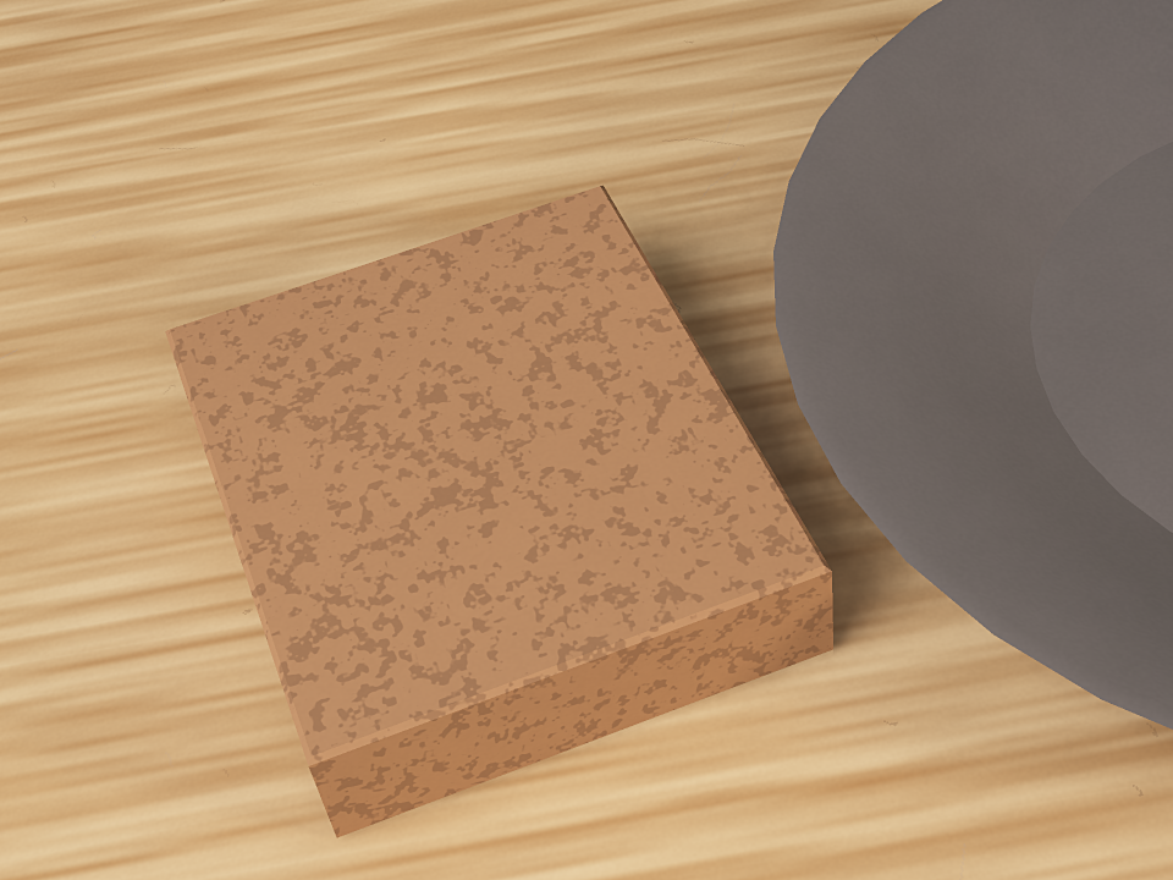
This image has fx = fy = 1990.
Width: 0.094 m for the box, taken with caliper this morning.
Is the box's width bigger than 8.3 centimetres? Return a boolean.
True
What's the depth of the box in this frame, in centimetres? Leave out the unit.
35.8
